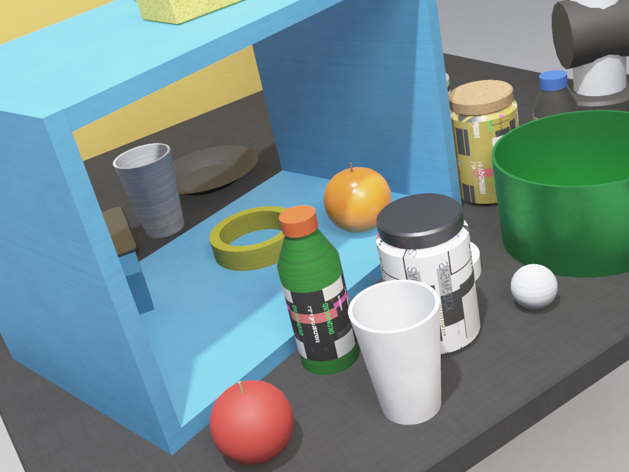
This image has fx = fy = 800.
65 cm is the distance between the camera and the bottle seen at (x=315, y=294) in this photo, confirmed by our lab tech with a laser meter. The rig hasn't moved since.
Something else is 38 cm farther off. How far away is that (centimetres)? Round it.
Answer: 103 cm.
